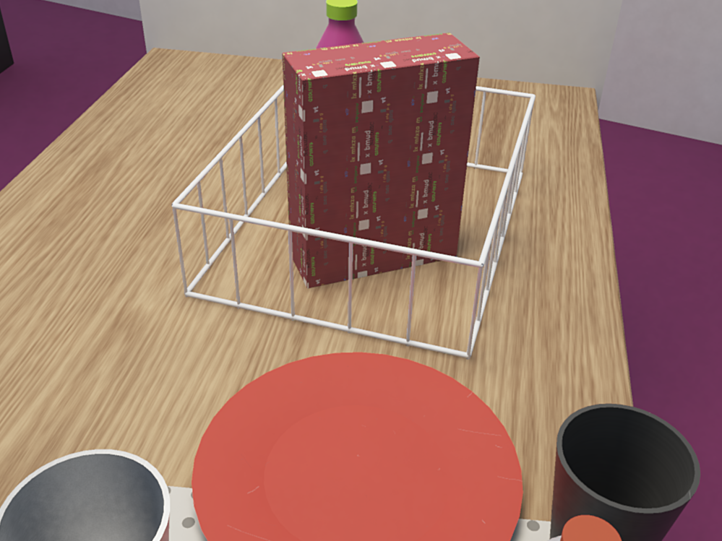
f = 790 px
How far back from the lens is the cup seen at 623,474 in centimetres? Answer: 52 centimeters.
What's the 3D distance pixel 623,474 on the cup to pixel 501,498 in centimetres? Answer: 8 centimeters.
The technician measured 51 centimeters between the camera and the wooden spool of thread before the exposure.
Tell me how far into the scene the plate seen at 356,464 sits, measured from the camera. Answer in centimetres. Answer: 58 centimeters.
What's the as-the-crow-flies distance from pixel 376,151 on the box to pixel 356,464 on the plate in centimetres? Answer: 27 centimeters.
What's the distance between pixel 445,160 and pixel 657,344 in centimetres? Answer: 148 centimeters.
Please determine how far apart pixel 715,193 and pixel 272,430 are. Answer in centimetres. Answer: 237 centimeters.
